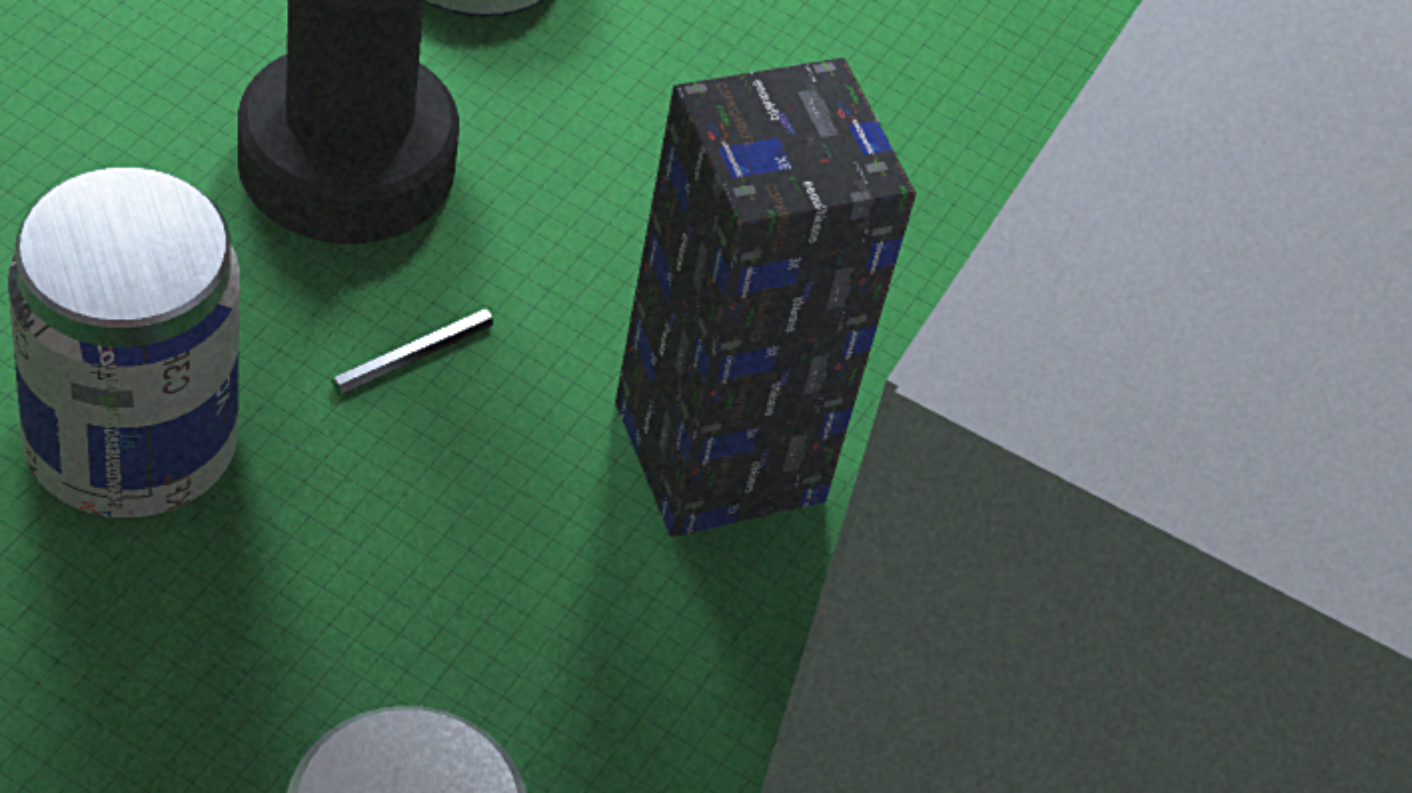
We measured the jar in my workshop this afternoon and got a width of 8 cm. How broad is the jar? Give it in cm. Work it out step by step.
Physical size: about 8.0 cm (as stated)
There's nothing to calculate: the width is 8.0 cm.
